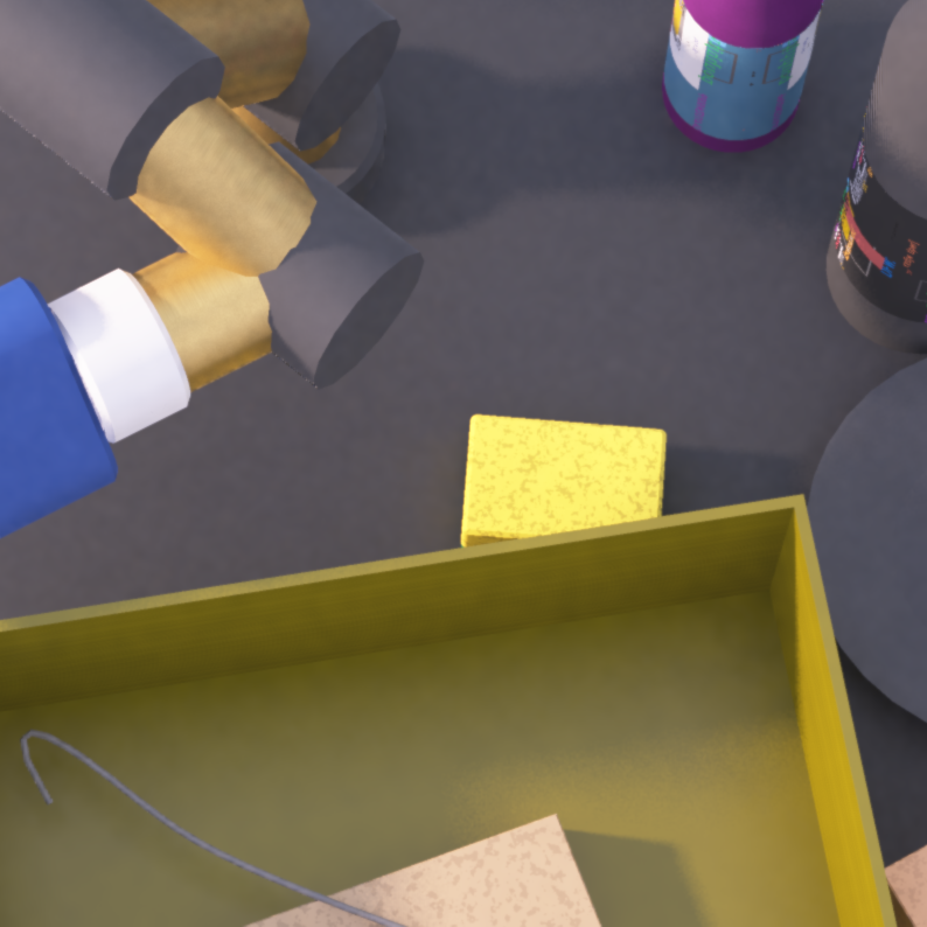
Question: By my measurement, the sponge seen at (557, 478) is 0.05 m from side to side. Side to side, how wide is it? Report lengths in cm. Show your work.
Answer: True size = 5.0 cm, as given
So the width is 5.0 cm.
